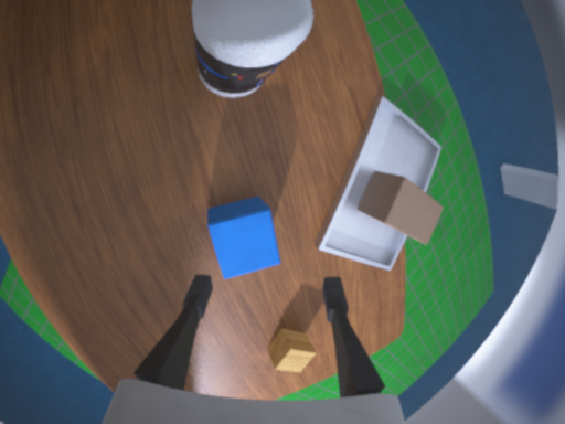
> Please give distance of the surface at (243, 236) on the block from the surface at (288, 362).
16.4 cm
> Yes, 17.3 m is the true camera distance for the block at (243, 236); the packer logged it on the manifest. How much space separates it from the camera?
That 17.3 m doesn't fit this picture. I'd estimate 17.3 cm.
